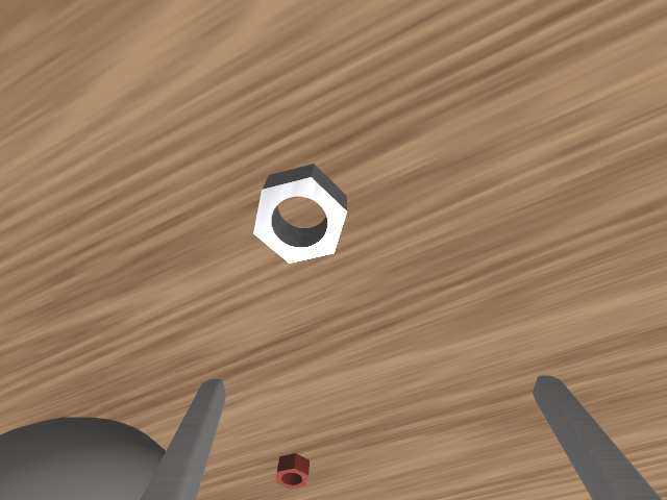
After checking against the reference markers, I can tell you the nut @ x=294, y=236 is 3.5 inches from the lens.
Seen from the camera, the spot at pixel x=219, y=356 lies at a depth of 4.5 inches.
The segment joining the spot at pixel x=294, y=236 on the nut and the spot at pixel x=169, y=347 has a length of 2.2 inches.
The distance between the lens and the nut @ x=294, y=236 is 3.5 inches.
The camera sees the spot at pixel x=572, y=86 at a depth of 3 inches.
